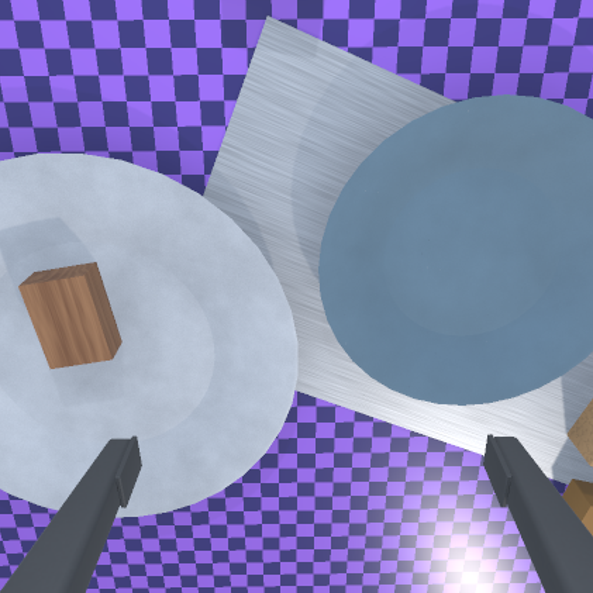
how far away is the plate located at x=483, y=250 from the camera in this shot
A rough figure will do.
Around 35 cm.
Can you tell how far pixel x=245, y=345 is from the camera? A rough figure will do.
Around 37 cm.
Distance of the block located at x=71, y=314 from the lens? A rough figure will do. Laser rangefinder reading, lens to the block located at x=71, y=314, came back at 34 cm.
34 cm.
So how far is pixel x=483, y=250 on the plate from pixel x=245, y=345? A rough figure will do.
Around 16 cm.
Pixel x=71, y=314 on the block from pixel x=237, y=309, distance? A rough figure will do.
Around 10 cm.
